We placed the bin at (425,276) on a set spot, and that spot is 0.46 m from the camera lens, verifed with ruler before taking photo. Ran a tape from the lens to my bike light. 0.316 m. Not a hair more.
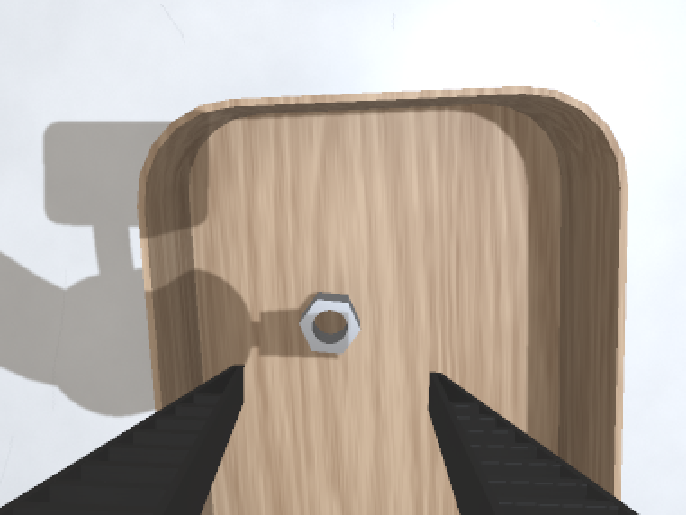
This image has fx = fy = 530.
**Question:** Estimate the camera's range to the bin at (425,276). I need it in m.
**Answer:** 0.46

